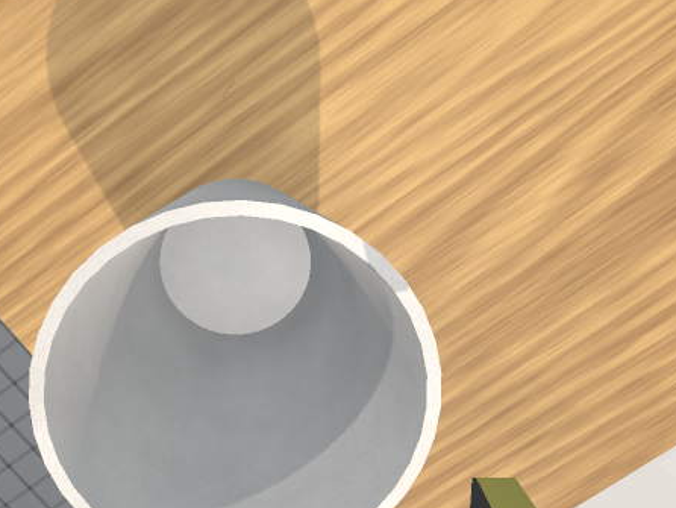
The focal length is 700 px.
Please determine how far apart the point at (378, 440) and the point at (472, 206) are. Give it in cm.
Approximately 11.5 cm.
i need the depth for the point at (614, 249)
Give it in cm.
26.8 cm.
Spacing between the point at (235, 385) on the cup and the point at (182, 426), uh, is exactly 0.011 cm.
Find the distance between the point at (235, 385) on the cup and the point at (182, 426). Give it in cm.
About 3.1 cm, going by the photo. Is 0.011 cm a typo?
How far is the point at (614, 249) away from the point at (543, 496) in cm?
Straight line: 10.4 cm.
